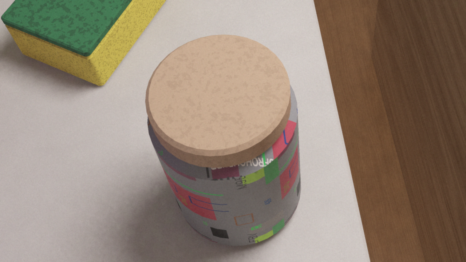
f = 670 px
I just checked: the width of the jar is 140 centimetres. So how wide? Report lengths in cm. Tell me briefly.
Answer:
It looks closer to 6.9 centimetres, so I'd double-check that 140 centimetres.
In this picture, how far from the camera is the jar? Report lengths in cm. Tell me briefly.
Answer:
Roughly 29.4 centimetres from the viewpoint.
